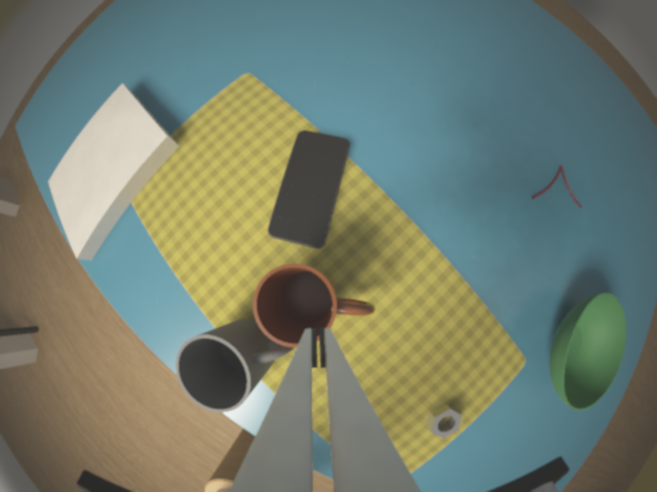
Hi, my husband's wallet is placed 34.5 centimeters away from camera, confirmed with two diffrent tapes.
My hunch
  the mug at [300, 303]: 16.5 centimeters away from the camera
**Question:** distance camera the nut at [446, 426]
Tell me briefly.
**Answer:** It's about 27.4 centimeters away.

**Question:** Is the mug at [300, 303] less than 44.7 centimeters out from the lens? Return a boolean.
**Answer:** True

